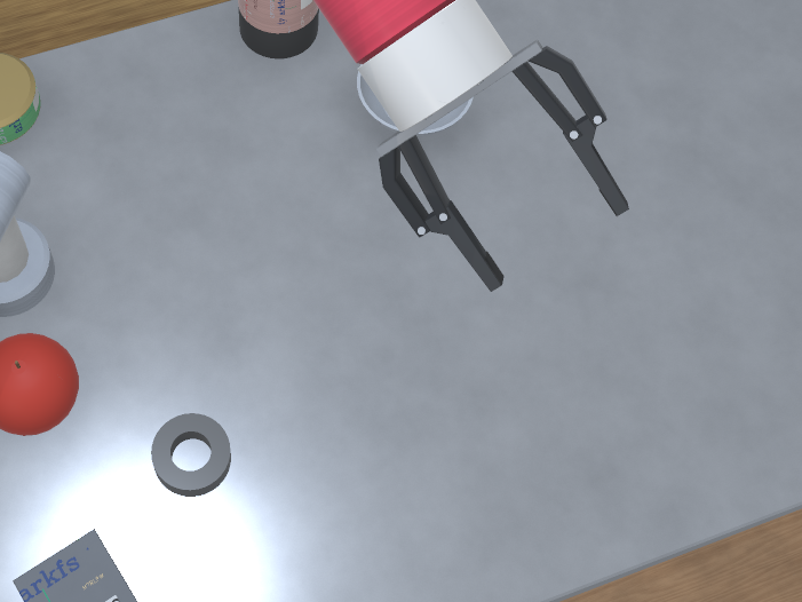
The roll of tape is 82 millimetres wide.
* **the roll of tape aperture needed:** 82 millimetres.
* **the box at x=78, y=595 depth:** 1188 millimetres.
